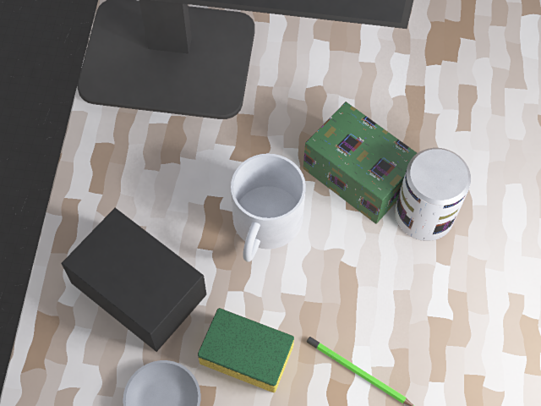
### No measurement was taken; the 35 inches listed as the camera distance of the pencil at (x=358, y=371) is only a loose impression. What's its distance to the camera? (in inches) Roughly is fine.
42

